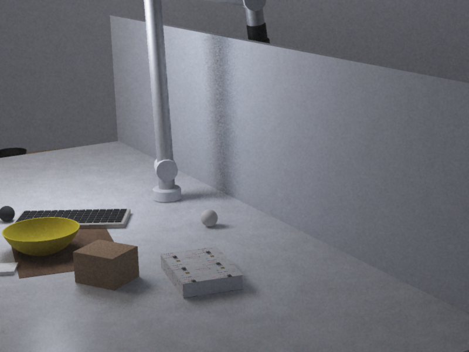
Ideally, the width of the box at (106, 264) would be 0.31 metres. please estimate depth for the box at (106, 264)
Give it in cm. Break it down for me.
True size ≈ 14.7 cm
Opposite edges: (73, 259), (138, 270)
Size in pixels = √((138 − 73)² + (270 − 259)²) = 66 px
Focal length ≈ 920 px
Distance = focal length × true size / size in pixels = 920 × 14.7 / 66 = 204.9 cm
